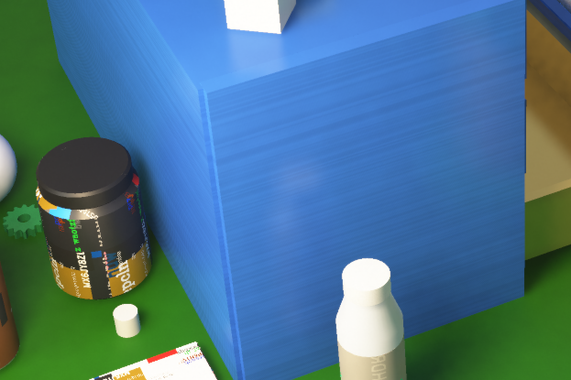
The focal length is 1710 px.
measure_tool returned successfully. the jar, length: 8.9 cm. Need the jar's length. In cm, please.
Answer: 8.9
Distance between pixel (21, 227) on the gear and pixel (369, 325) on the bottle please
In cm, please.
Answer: 27.1
